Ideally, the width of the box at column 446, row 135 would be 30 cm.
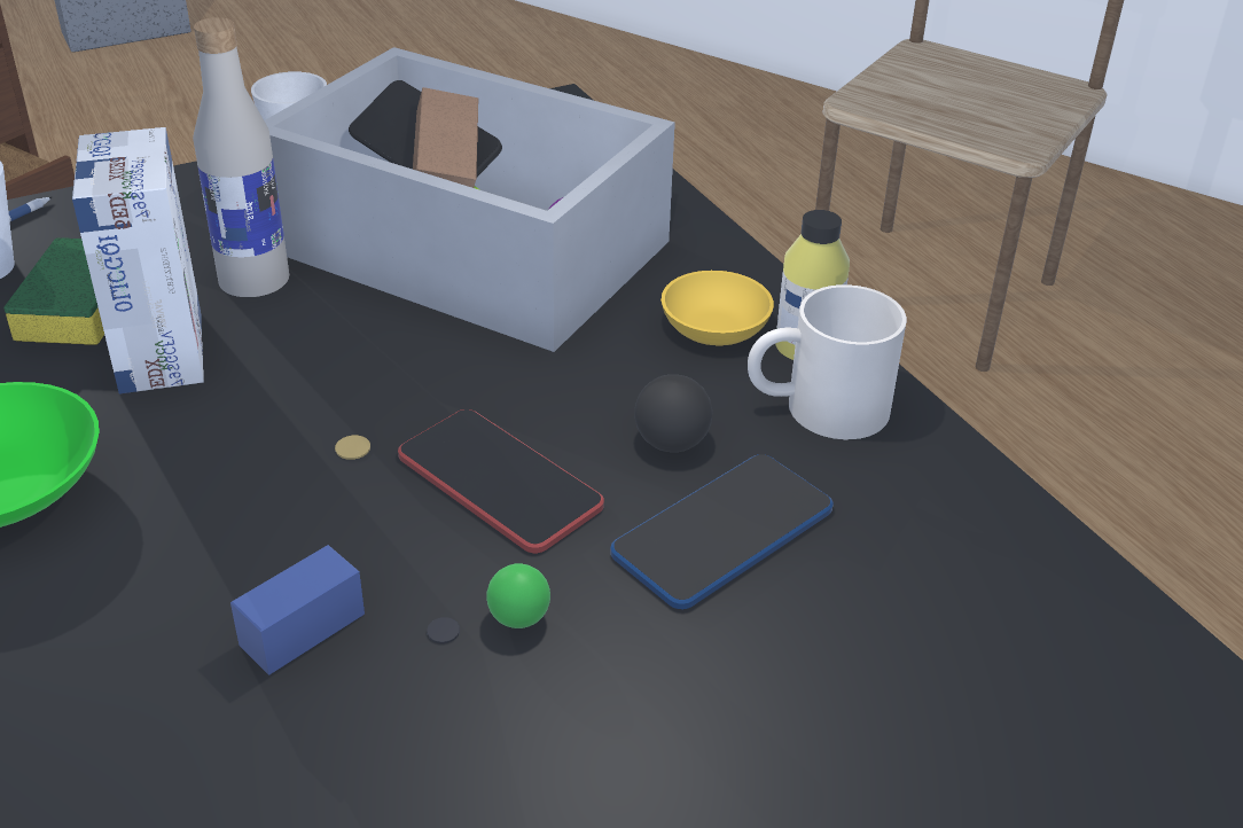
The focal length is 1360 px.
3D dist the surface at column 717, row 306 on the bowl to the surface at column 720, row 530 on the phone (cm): 28
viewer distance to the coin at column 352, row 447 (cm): 99
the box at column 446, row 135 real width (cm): 5
